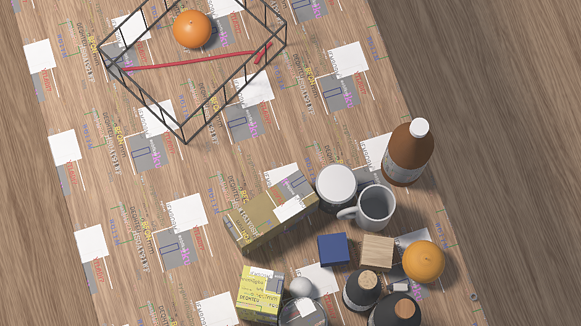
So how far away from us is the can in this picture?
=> 2.12 metres
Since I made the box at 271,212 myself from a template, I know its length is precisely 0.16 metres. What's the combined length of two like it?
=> 0.32 metres
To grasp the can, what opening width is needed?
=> 0.07 metres
